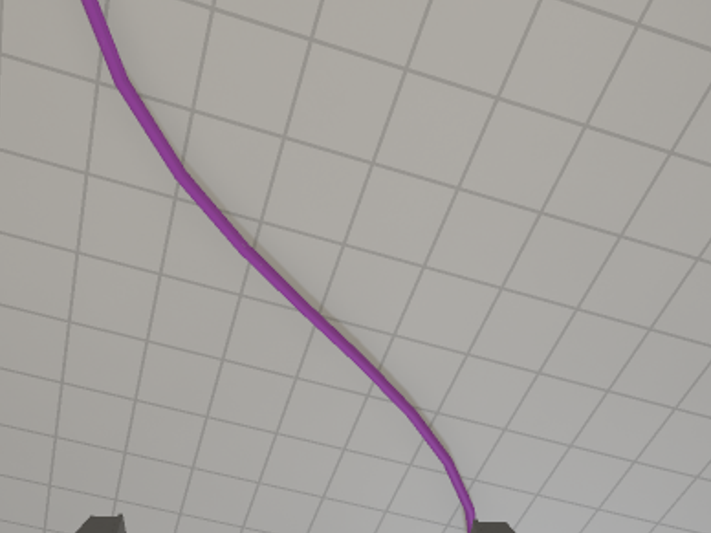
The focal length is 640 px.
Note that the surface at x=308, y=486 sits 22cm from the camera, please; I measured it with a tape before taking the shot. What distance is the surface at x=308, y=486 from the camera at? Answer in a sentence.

The surface at x=308, y=486 sits 22cm from the camera.

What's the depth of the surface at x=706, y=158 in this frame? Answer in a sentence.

The camera sees the surface at x=706, y=158 at a depth of 17.7cm.

